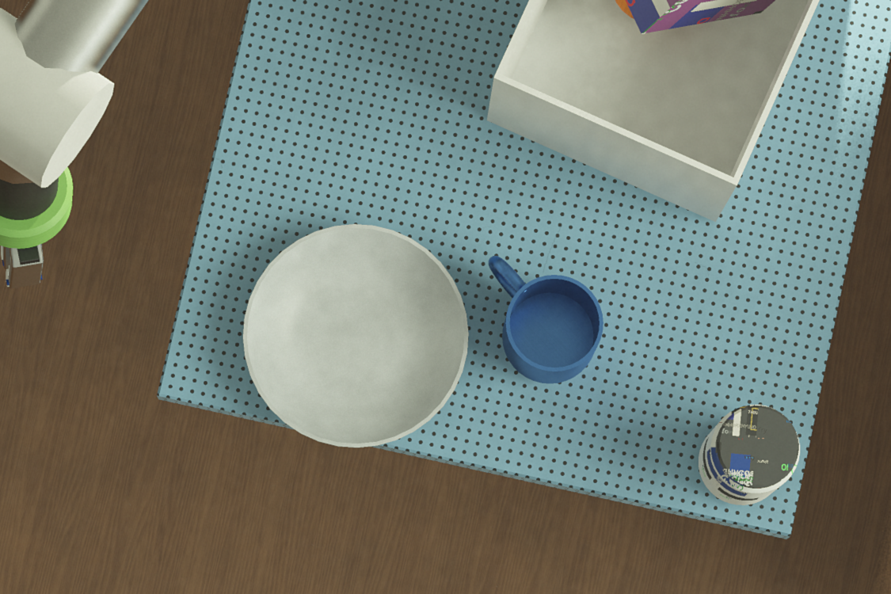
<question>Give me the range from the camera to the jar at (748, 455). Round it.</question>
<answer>2.8m</answer>
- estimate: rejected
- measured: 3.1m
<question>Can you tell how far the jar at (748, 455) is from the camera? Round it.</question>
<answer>3.1m</answer>
